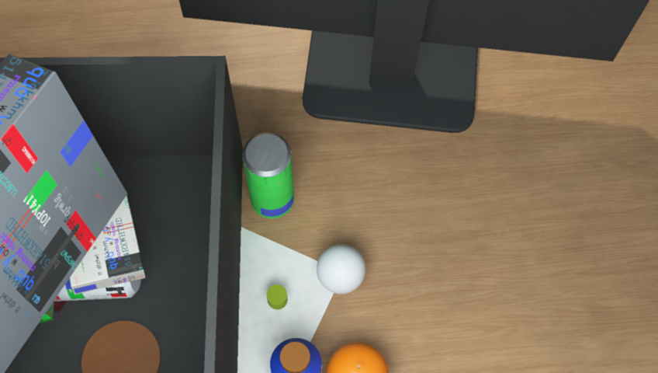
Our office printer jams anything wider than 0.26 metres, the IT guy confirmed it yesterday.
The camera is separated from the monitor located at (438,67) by 1.107 metres.
